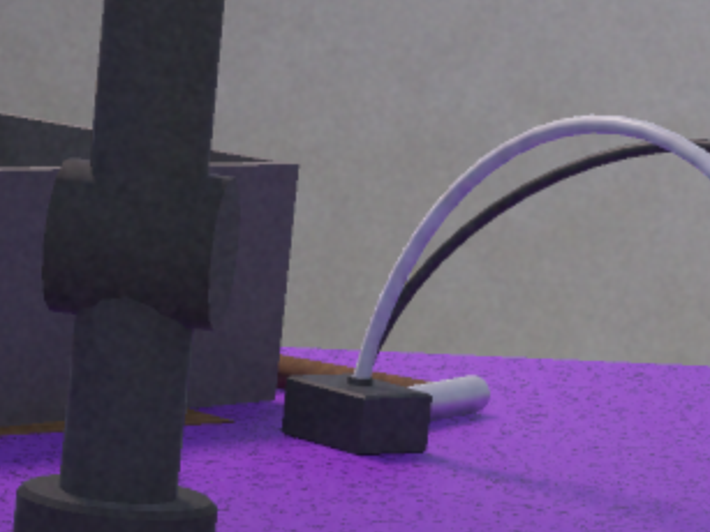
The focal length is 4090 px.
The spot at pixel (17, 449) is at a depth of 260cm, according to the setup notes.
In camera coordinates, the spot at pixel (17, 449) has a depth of 260cm.
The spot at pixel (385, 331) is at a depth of 275cm.
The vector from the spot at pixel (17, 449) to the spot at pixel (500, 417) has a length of 47cm.
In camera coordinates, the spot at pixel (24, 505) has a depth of 227cm.
